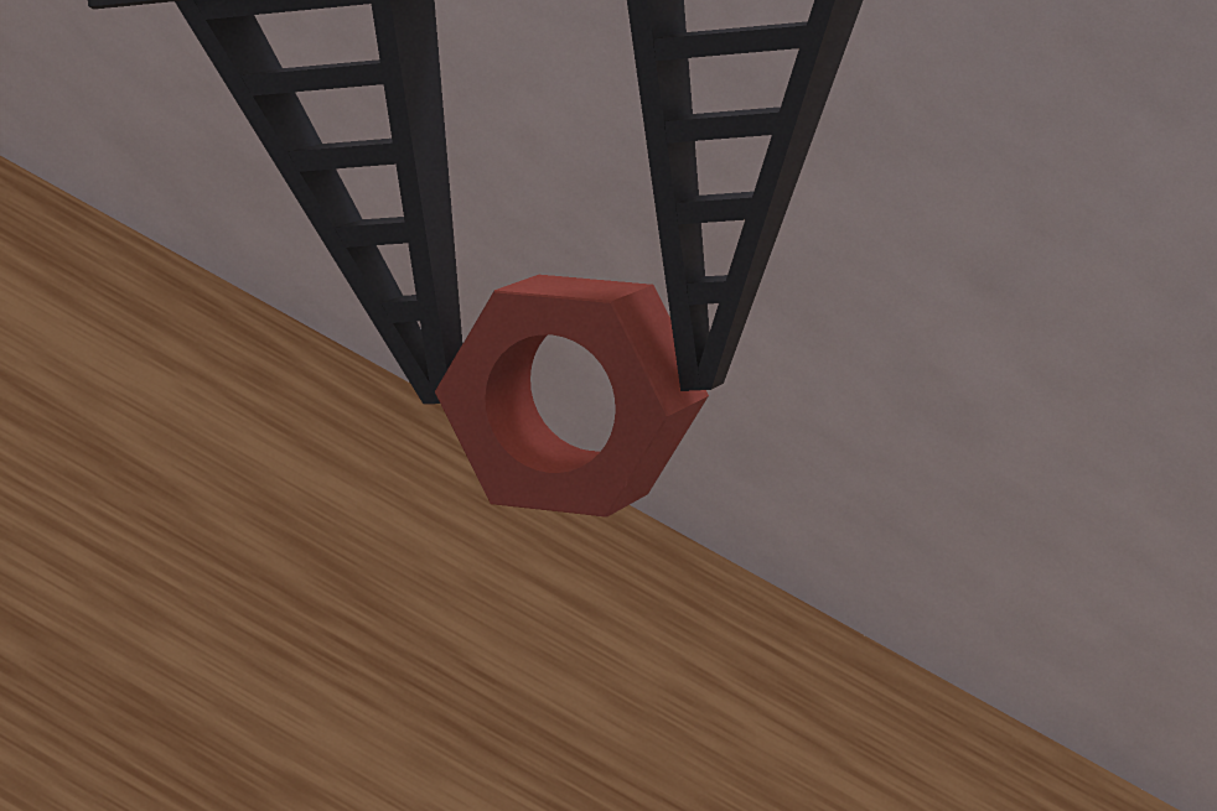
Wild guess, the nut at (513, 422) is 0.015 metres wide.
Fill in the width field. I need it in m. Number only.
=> 0.035
